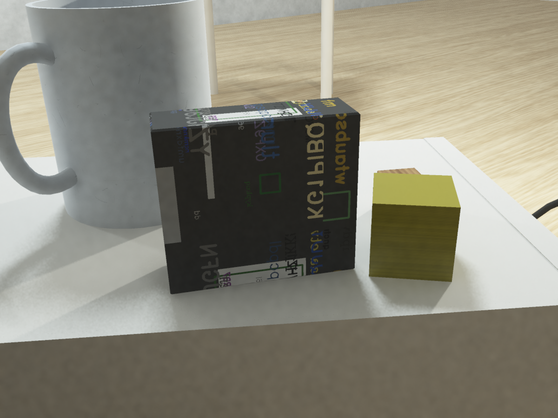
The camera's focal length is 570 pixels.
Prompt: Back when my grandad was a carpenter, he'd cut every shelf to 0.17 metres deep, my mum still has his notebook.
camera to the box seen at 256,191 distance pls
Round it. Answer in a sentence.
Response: That's 0.24 metres.

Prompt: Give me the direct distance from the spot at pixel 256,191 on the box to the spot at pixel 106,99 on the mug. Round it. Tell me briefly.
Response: Estimated: 0.1 metres.

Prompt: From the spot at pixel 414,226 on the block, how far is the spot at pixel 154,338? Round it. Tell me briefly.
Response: Estimated: 0.12 metres.

